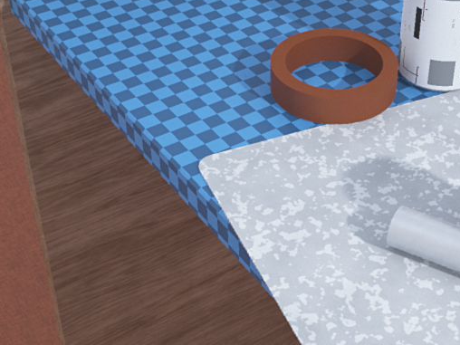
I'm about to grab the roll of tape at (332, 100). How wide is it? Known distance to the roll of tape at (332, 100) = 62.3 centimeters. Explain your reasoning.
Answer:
Distance ≈ 62.3 cm (given)
Opposite edges: (270, 76), (397, 76)
Size in pixels = 397 - 270 = 127 px
Focal length ≈ 960 px
True size = distance · size in pixels / focal length = 62.3 · 127 / 960 = 8.2 cm
